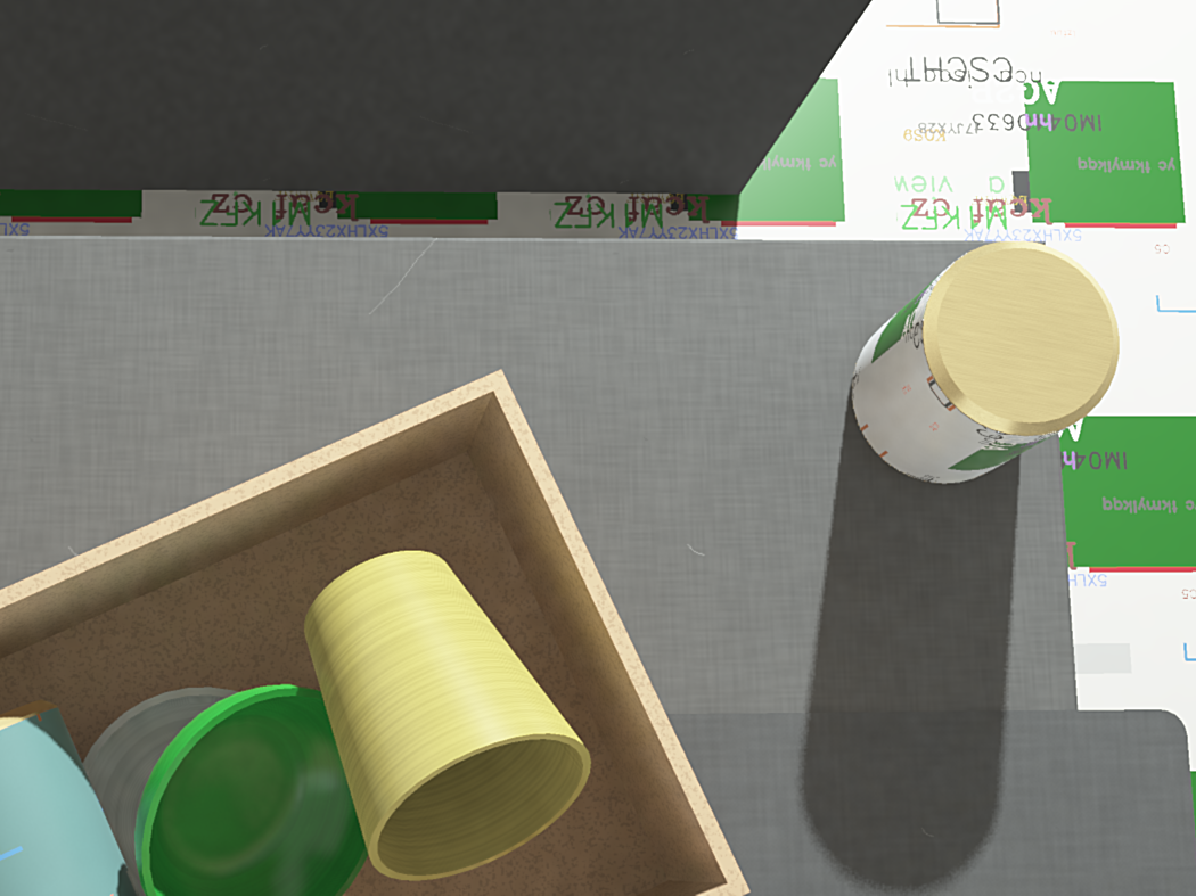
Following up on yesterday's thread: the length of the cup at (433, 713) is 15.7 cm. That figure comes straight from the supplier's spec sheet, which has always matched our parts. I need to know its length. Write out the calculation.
Real size ≈ 15.7 cm (given)
Answer: 15.7 cm
